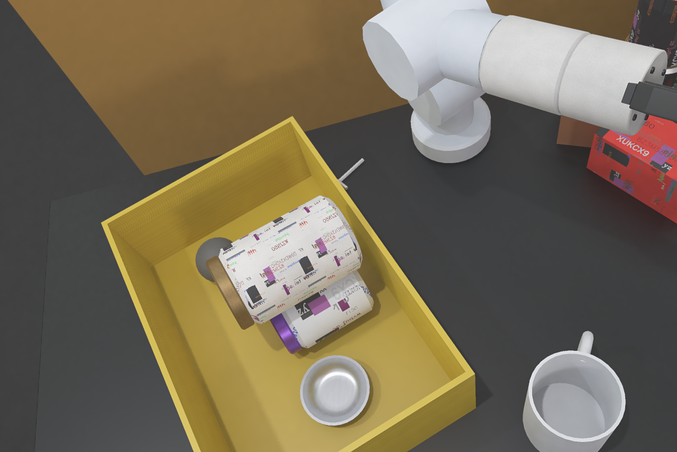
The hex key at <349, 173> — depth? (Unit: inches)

It's roughly 34.5 inches from the lens.

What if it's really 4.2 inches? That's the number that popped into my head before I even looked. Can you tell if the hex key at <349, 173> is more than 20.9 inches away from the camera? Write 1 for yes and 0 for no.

1

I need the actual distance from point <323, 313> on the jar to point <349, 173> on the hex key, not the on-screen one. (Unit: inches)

That's roughly 9.3 inches.

